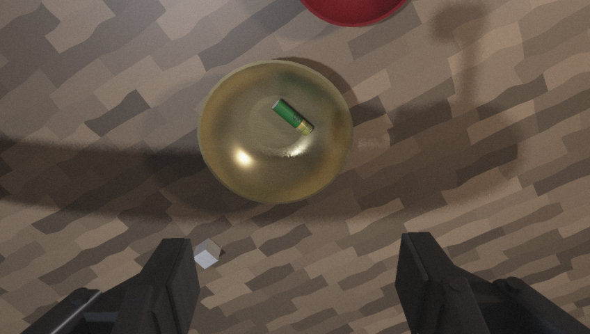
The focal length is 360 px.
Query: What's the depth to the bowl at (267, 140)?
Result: 17in
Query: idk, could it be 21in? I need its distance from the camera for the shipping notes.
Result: 17in
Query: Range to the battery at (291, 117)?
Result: 15.9in
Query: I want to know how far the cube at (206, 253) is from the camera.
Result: 19.1in
